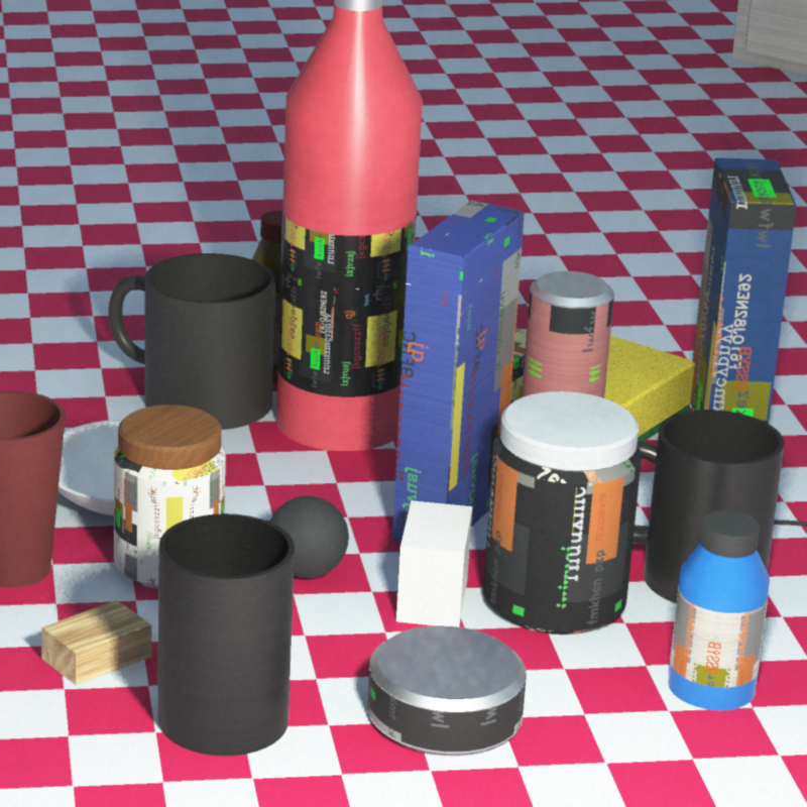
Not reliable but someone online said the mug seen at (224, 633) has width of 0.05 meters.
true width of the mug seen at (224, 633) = 0.07 meters.
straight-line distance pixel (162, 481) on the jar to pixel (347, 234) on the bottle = 0.24 meters.
